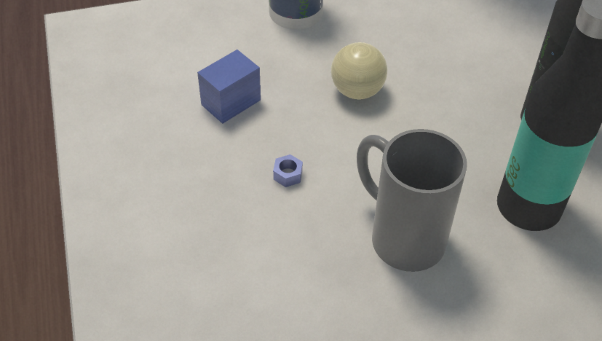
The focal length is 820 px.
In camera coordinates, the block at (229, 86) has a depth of 31 inches.
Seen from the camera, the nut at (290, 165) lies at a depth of 30.5 inches.
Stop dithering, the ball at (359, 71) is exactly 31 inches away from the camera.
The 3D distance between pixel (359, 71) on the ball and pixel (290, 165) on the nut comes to 4.5 inches.
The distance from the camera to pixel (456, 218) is 29 inches.
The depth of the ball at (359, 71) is 31 inches.
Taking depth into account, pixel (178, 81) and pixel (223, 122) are 3 inches apart.
